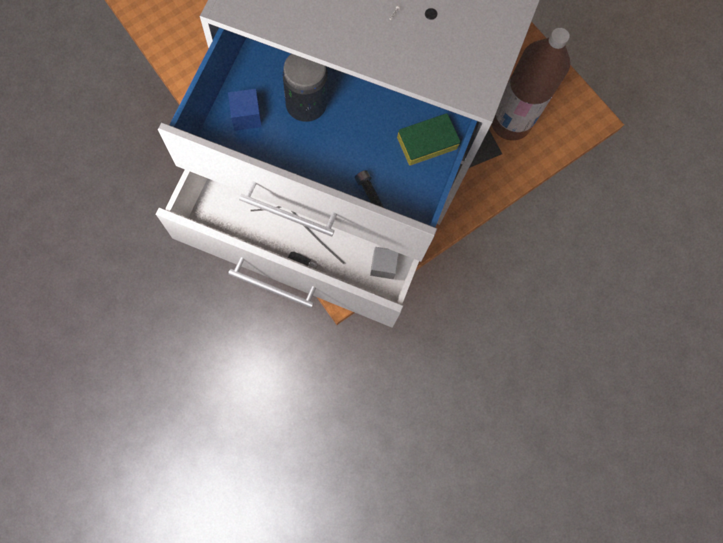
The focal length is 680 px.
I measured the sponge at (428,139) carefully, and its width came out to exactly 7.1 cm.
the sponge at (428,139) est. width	7.1 cm.
